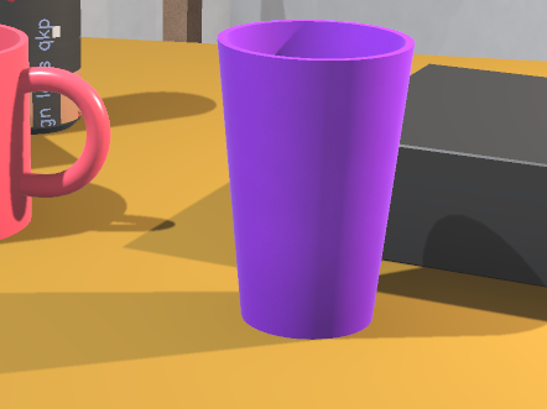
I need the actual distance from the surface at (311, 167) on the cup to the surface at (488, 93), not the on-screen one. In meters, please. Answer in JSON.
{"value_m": 0.195}
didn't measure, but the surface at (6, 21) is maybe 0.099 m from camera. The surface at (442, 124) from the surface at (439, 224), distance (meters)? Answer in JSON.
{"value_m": 0.05}
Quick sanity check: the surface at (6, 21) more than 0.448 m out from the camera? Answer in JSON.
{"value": true}
